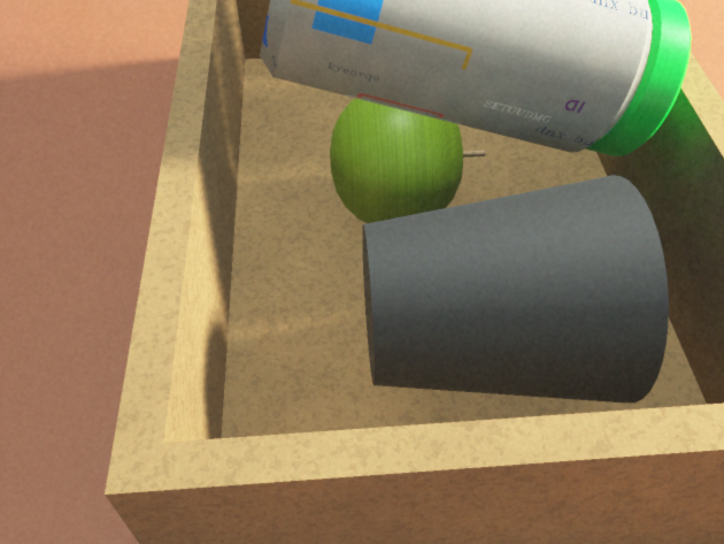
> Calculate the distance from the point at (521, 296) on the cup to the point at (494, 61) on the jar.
roughly 8 cm
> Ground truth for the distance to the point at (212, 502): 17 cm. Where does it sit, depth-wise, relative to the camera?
Based on your figure, 17 cm.
